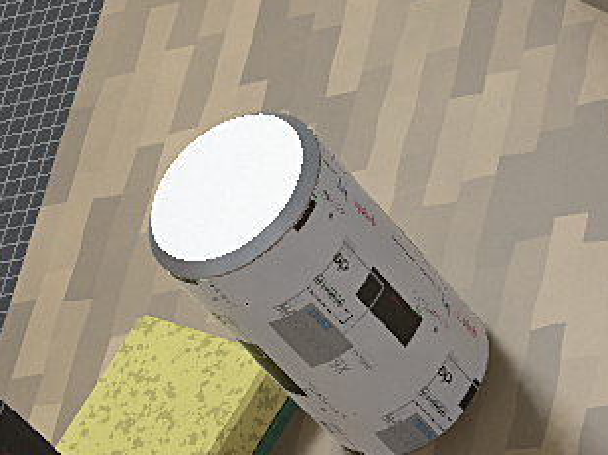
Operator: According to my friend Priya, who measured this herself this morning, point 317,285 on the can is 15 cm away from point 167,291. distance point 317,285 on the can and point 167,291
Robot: The direct distance between point 317,285 on the can and point 167,291 works out to 15 cm.
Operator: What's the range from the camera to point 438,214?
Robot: Point 438,214 is at a depth of 93.6 cm.
